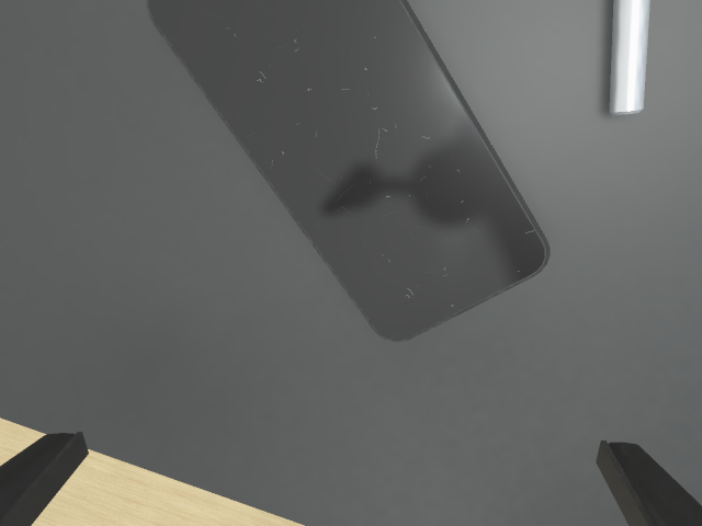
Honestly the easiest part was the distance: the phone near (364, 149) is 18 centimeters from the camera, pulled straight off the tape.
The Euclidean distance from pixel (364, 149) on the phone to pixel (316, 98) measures 3 centimeters.
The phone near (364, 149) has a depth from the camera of 18 centimeters.
